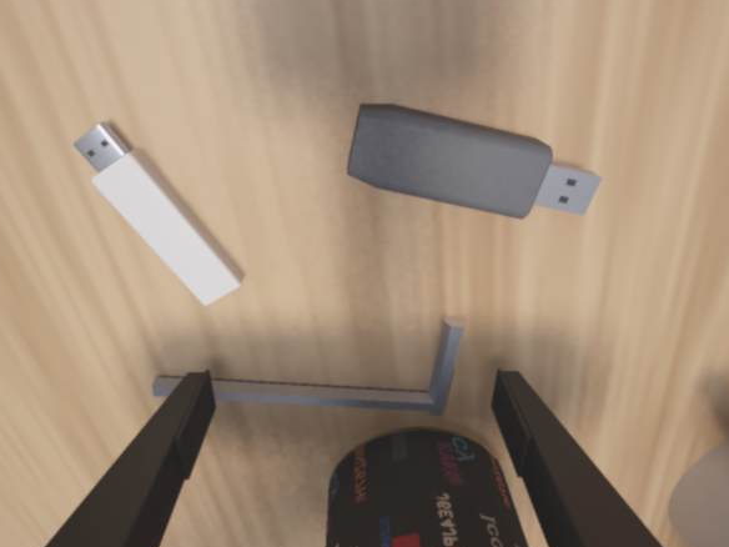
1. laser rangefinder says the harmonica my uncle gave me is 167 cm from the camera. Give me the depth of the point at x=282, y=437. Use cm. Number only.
13.3
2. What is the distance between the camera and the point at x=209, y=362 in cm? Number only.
11.9
